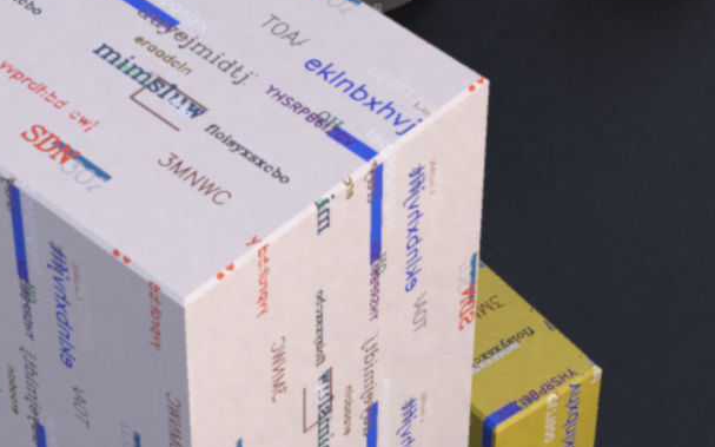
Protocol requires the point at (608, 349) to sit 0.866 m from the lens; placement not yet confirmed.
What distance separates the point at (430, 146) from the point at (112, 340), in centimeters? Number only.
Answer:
5.7
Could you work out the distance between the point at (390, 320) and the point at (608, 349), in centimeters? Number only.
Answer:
17.5
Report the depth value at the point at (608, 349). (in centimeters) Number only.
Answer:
62.2
